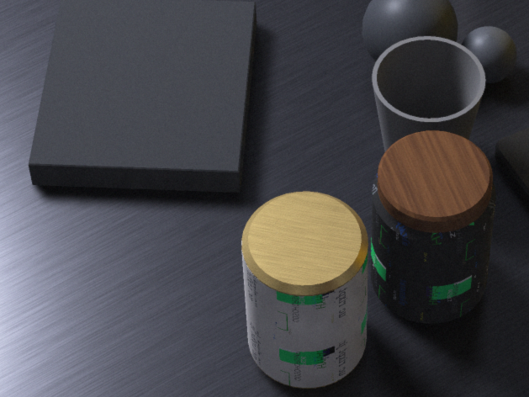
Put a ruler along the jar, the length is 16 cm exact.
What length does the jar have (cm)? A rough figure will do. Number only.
16
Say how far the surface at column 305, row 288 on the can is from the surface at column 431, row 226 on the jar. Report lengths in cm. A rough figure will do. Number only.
11
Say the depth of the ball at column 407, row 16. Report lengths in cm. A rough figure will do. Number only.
157
